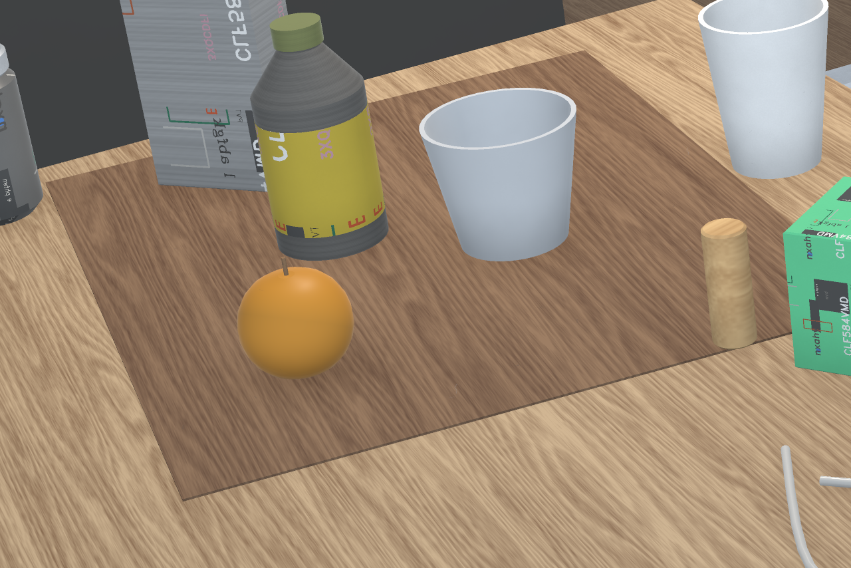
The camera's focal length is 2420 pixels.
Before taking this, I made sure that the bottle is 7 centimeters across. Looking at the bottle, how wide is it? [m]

0.07 meters.

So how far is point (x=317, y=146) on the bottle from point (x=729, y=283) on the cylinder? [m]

About 0.3 meters.

